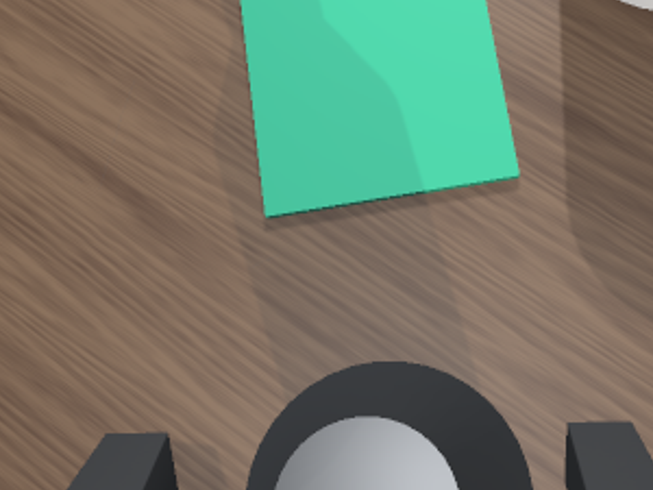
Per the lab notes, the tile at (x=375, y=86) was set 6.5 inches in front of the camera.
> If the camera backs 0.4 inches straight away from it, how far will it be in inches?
6.9 inches
